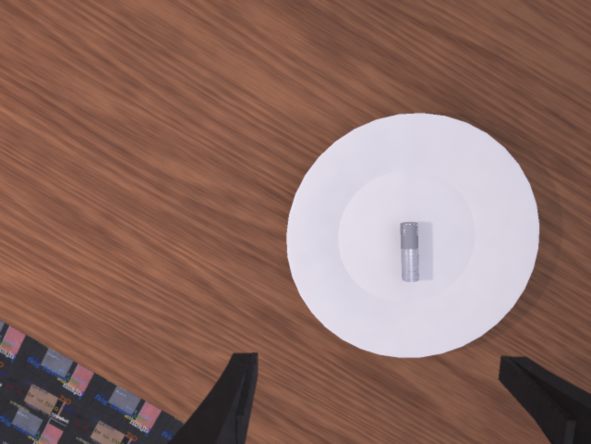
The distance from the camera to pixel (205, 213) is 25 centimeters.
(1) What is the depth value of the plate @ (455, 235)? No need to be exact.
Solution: 24 centimeters.
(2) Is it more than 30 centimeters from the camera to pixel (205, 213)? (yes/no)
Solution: No.
